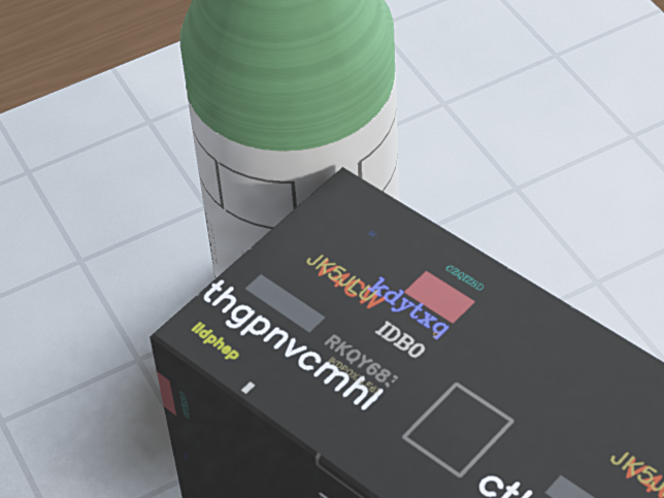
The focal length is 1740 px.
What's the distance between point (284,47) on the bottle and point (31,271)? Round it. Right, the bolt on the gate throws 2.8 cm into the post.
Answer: About 13 cm
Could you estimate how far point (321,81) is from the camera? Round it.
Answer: About 37 cm
